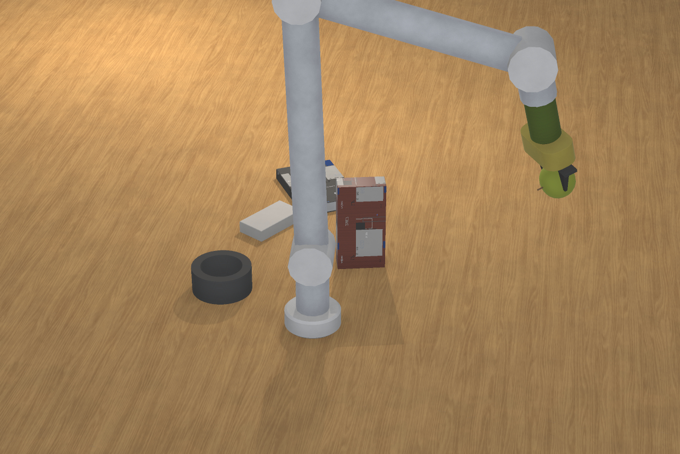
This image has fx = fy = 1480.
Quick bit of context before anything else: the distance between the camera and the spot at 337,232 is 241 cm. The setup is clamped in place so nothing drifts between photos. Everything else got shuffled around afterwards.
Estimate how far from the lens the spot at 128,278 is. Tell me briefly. 241 cm.
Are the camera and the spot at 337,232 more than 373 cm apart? No
